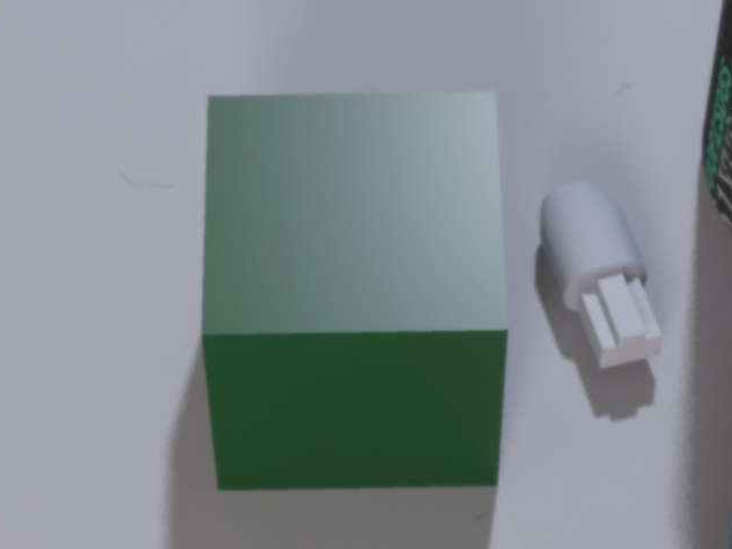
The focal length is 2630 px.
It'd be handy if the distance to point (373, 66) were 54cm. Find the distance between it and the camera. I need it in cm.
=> 54.5cm
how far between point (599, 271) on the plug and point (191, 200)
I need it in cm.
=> 8.5cm
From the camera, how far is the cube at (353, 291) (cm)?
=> 44.9cm
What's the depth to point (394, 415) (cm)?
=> 46.6cm
